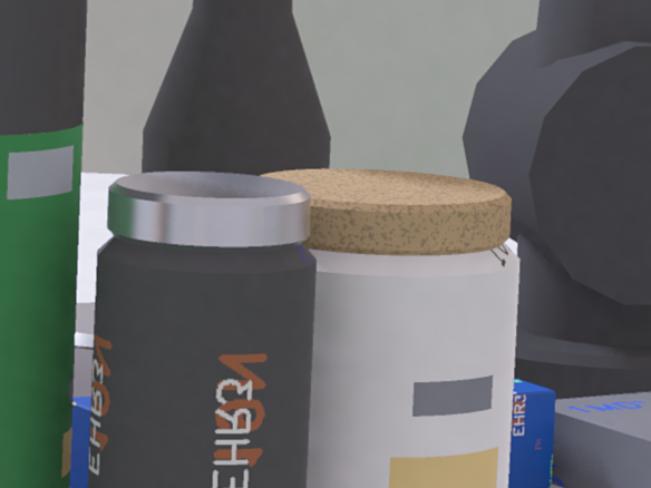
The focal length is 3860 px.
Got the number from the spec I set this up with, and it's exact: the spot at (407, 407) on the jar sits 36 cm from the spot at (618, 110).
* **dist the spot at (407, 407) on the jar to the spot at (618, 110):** 36 cm
